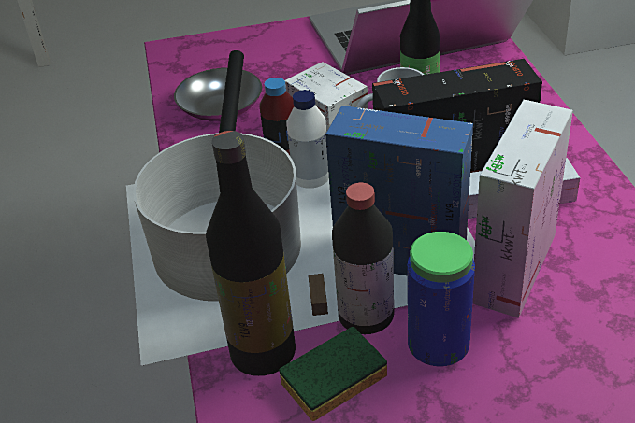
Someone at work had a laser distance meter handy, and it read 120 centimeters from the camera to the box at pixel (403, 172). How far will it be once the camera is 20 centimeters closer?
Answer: 100 centimeters
